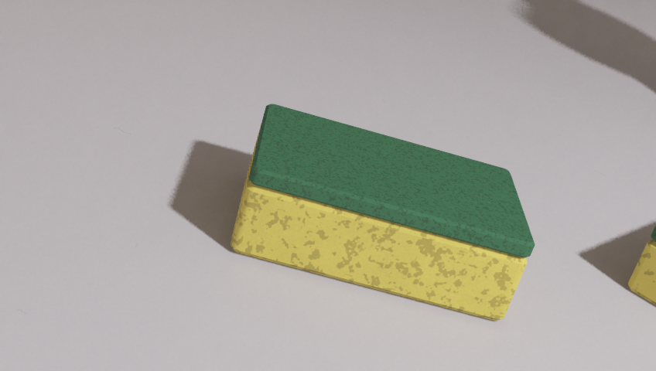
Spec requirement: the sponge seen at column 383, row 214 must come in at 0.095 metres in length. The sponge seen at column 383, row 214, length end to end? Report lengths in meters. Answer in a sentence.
The true length of the sponge seen at column 383, row 214, not its pixel size, is 0.096 metres.

